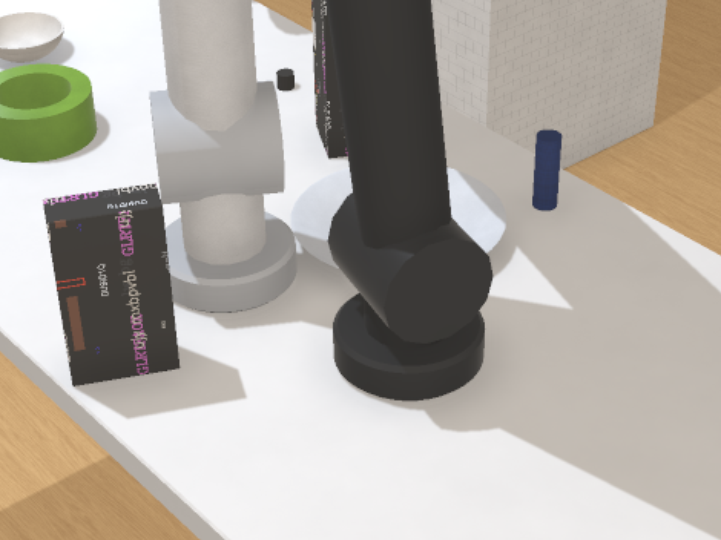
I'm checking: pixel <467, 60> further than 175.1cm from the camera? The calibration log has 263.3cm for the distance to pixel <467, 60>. Yes.
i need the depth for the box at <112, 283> 114.5cm.
